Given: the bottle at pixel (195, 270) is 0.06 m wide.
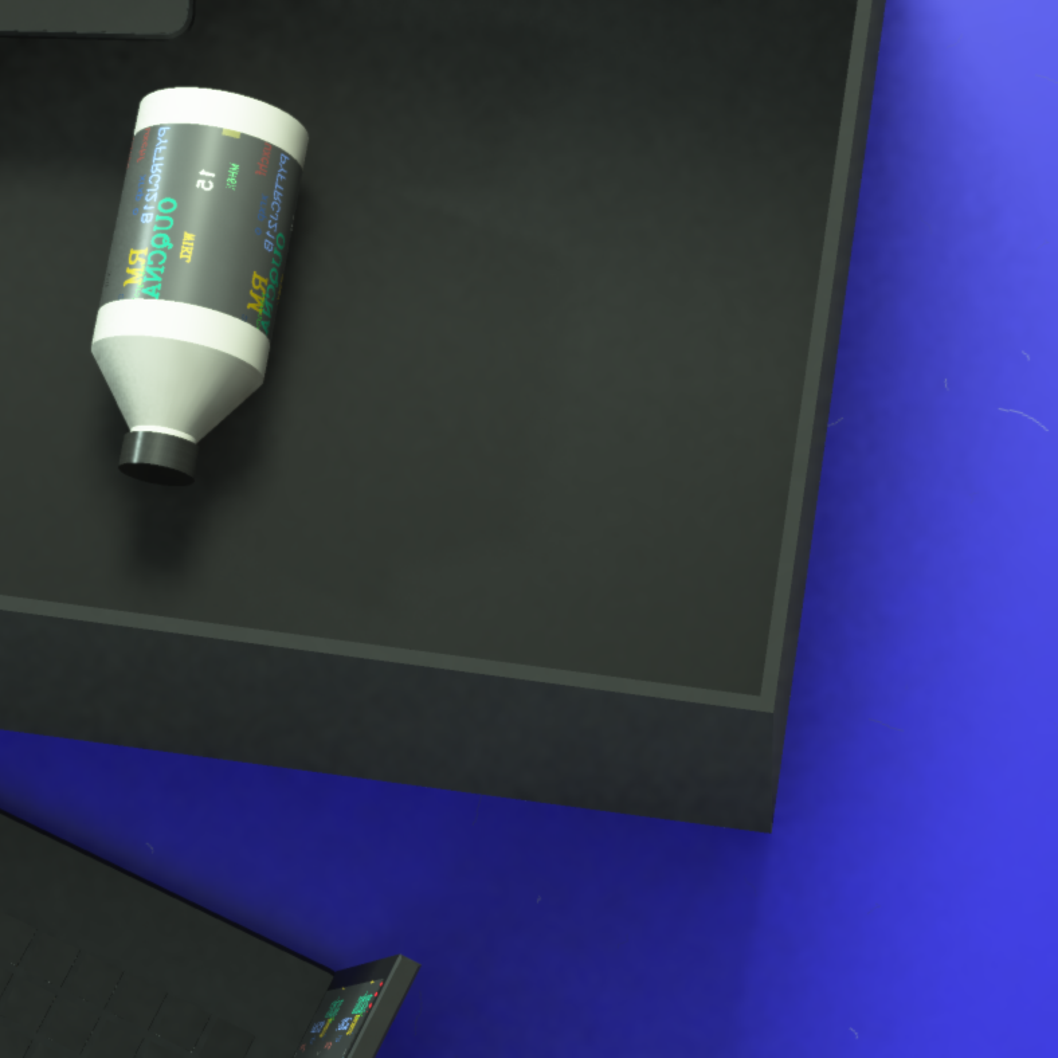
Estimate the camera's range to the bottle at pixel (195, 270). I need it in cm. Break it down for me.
Real span = 6.0 cm (from the question)
Edge pixels: (107, 271), (277, 304)
Span in pixels = sqrt((277 - 107)**2 + (304 - 271)**2) = 173 px
Focal length ~ 3300 px
Depth = focal length * real span / span in pixels = 3300 * 6.0 / 173 = 114.5 cm
